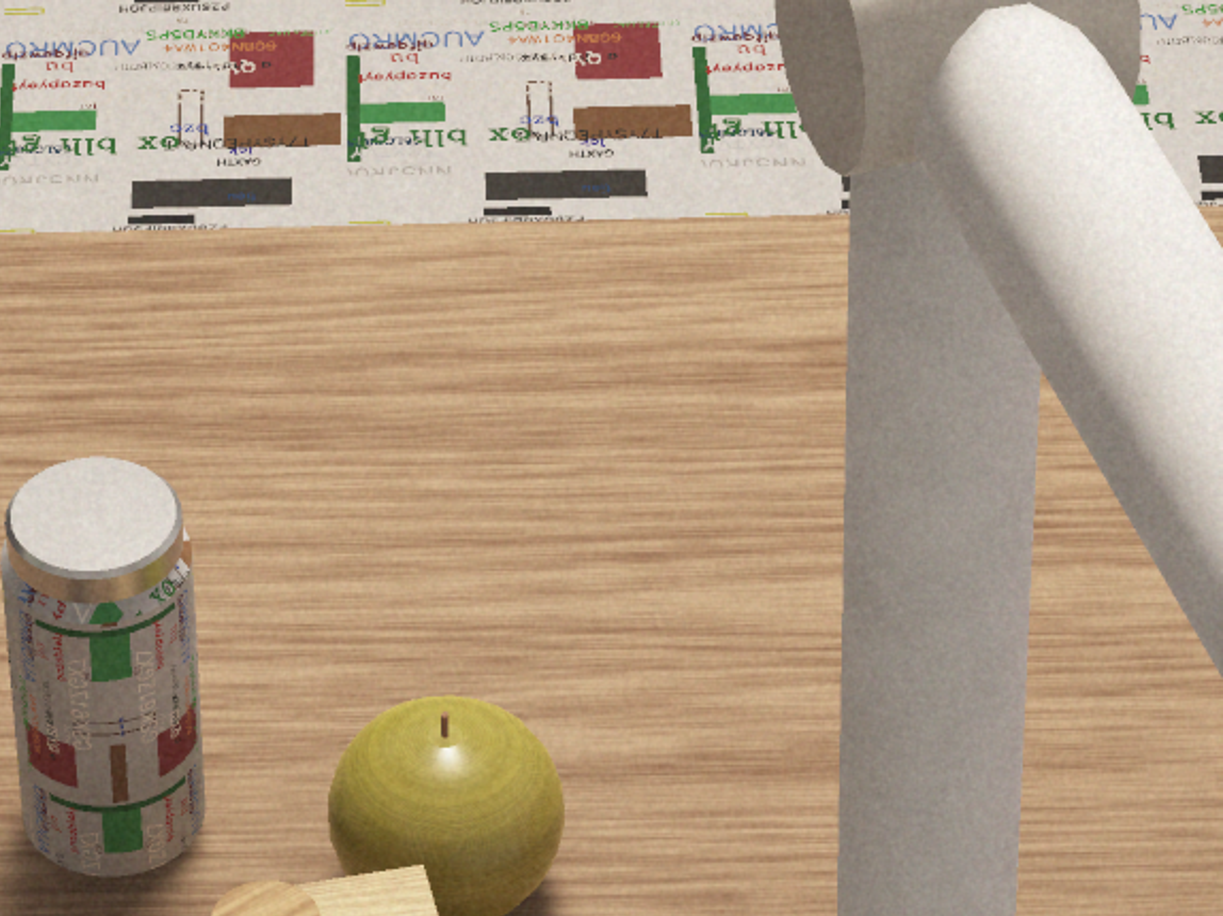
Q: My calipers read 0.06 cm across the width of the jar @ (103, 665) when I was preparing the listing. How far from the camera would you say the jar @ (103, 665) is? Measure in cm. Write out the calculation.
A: 0.06 cm can't be right, so I'll go by the picture.
Real size ≈ 6.3 cm
Opposite edges: (10, 671), (197, 661)
Apparent size = √((197 − 10)² + (671 − 661)²) = 187 px
Focal length ≈ 5640 px
Distance = focal length × real size / apparent size = 5640 × 6.3 / 187 = 190.0 cm
